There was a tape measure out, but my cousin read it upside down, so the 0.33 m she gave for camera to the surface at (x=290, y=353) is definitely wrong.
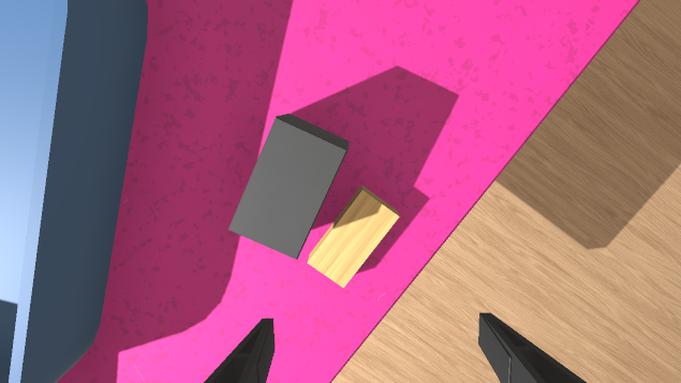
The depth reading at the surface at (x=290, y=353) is 0.299 m.
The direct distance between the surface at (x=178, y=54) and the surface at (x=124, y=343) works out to 0.195 m.
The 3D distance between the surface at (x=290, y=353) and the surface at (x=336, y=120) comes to 0.159 m.
